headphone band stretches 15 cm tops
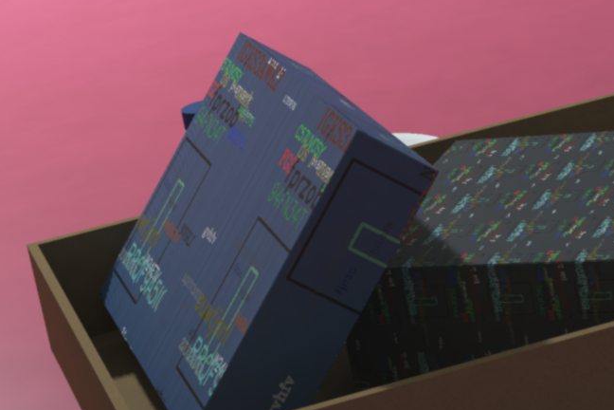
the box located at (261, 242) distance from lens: 137 cm
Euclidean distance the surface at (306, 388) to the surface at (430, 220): 17 cm
